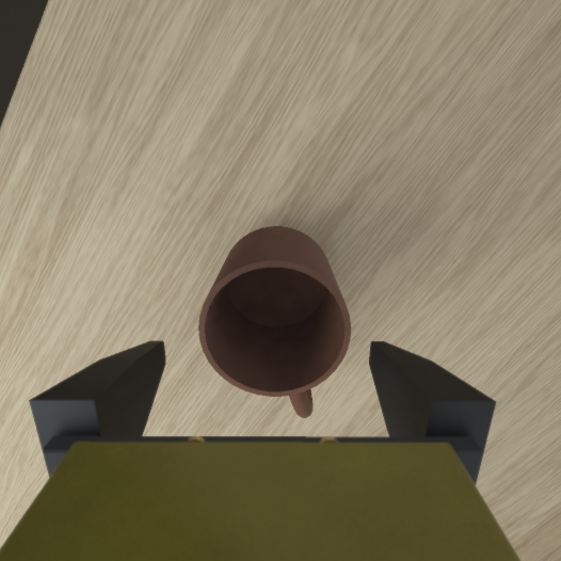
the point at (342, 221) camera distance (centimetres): 23.5
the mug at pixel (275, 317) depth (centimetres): 25.4
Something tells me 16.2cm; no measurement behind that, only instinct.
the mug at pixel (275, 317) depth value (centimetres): 25.4
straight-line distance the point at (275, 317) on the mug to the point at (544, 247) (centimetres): 18.4
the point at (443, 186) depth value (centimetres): 22.7
